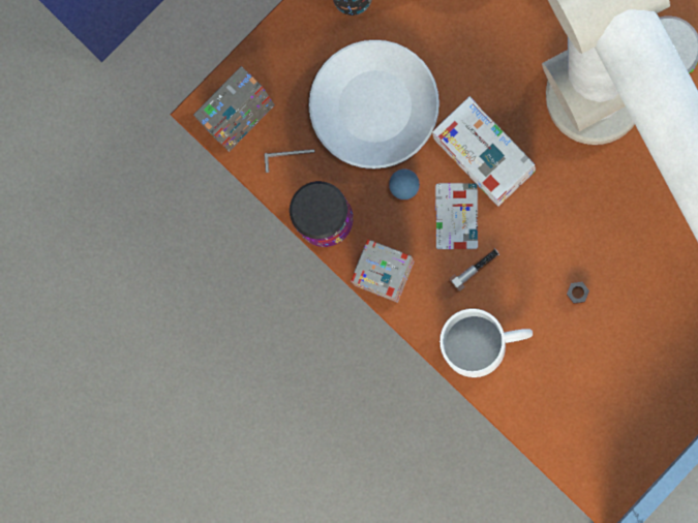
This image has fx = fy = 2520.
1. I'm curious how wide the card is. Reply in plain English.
Probably around 0.05 metres.
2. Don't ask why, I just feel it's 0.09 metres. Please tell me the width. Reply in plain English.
0.05 metres or so.
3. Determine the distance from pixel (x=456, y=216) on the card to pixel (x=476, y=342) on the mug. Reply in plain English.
About 0.17 metres apart.
